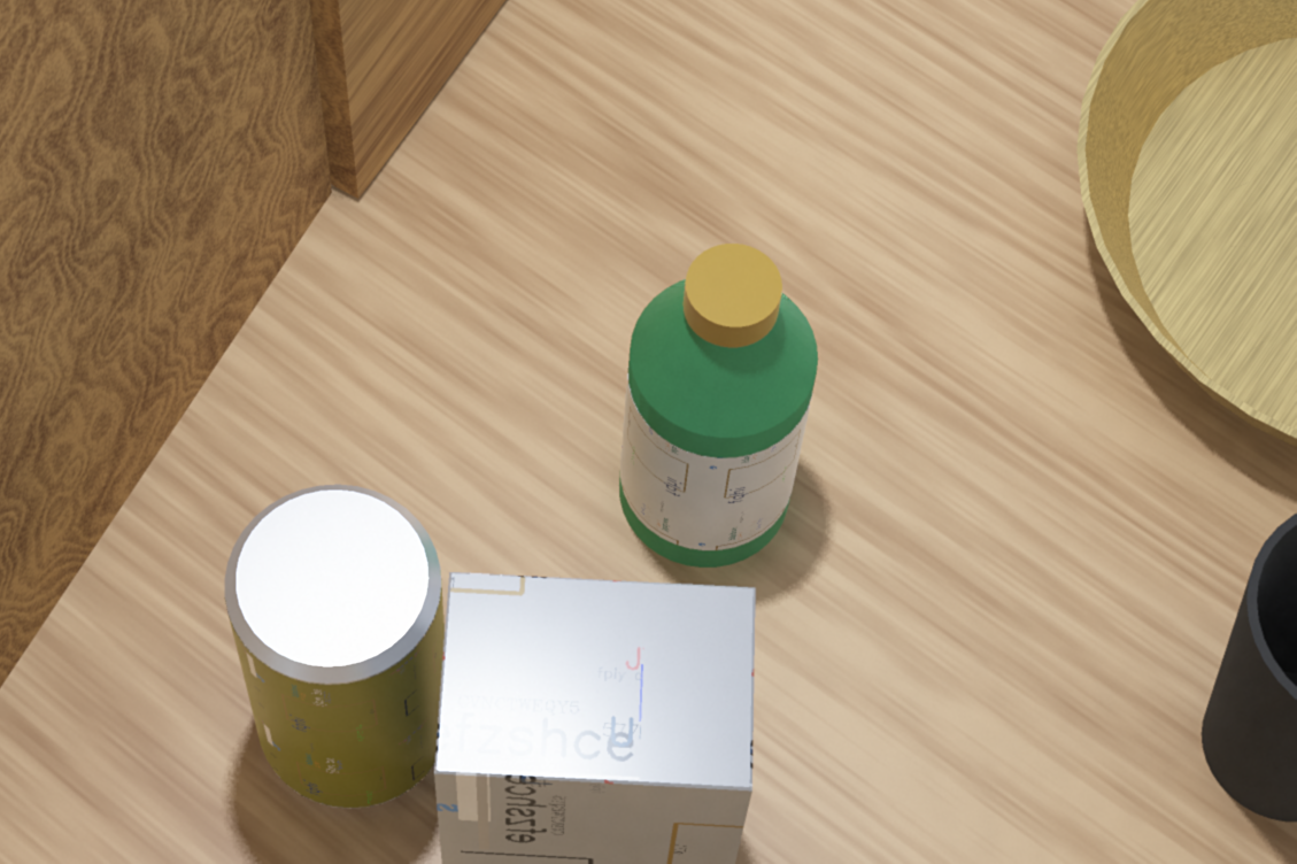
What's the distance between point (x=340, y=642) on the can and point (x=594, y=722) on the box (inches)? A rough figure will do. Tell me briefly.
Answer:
roughly 4 in
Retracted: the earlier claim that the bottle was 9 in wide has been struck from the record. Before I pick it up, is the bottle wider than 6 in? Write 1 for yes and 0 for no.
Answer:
0
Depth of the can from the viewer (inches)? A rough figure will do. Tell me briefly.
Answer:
About 31 in.
